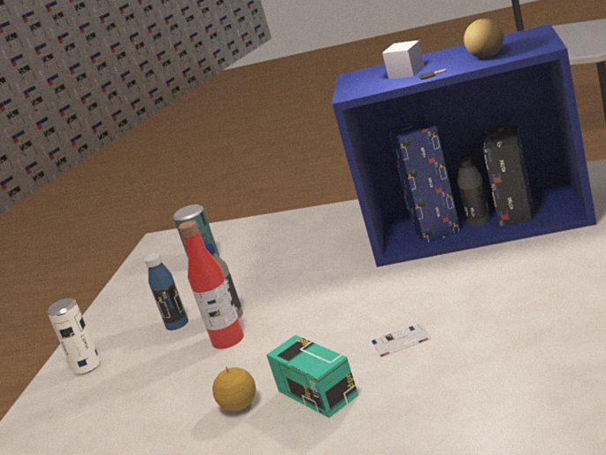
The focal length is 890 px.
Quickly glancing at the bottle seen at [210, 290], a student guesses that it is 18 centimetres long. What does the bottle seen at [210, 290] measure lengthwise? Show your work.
Depth ≈ 151.5 cm
Edge pixels: (186, 221), (230, 346)
Apparent size = √((230 - 186)² + (346 - 221)²) = 133 px
Actual size = depth × apparent size / focal length = 151.5 × 133 / 890 = 22.6 cm
